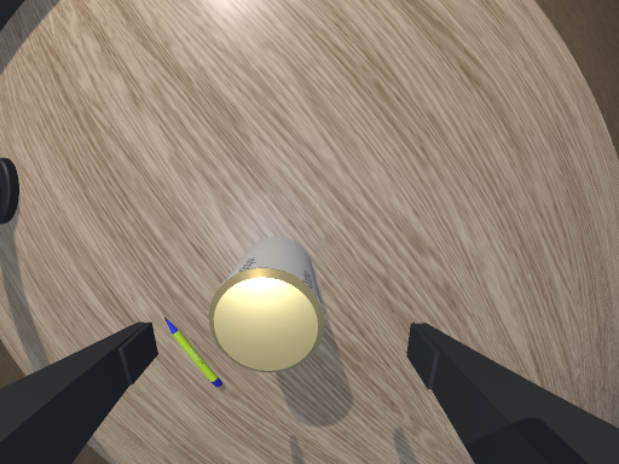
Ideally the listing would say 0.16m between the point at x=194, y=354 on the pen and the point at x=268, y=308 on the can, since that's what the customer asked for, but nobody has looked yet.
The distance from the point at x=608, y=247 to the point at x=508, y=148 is 0.28m.
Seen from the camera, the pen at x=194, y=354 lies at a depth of 0.27m.
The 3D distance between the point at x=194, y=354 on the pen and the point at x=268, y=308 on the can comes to 0.18m.
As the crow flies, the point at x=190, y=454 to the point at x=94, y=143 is 0.41m.
